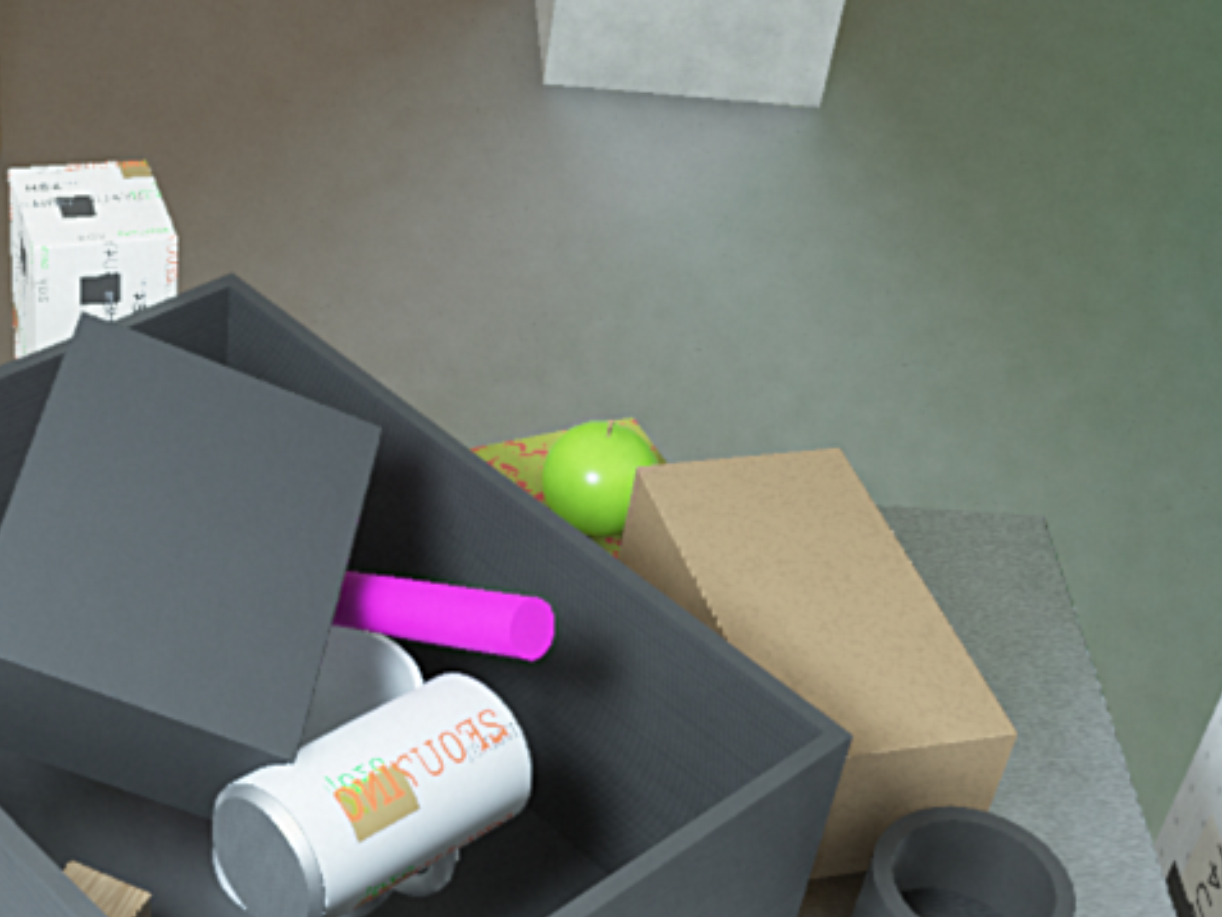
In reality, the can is 0.06 metres wide.
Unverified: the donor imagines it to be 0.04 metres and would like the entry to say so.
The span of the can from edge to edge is 0.06 metres.
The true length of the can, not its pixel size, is 0.13 metres.
